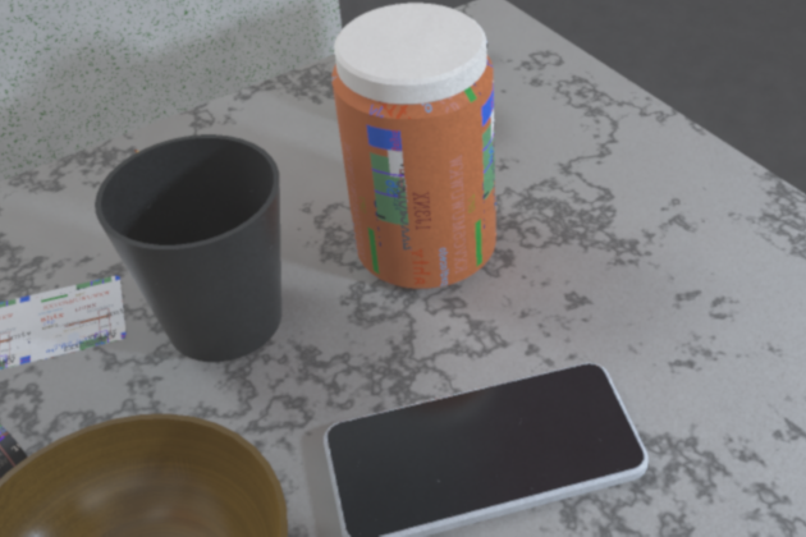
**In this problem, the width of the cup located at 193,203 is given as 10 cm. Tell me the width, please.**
10 cm.

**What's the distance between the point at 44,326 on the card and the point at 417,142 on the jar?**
Approximately 30.7 cm.

